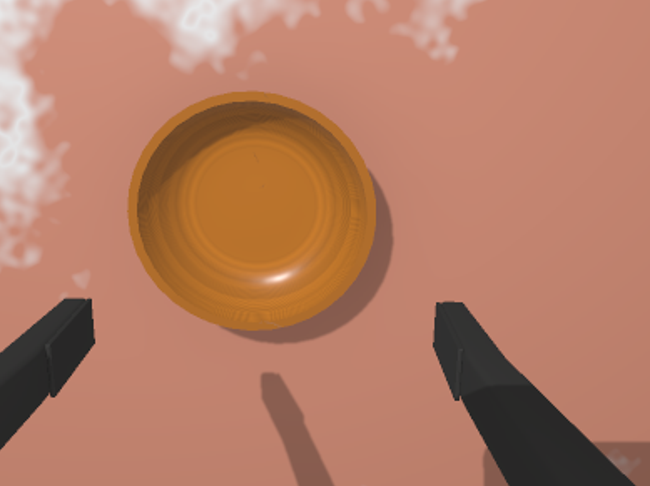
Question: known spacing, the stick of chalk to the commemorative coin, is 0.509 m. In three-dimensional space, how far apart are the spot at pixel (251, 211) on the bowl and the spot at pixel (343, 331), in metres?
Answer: Measured point to point, the spot at pixel (251, 211) on the bowl and the spot at pixel (343, 331) are 0.057 m apart.

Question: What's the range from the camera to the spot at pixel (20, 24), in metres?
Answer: The z-distance from the camera to the spot at pixel (20, 24) is 0.186 m.

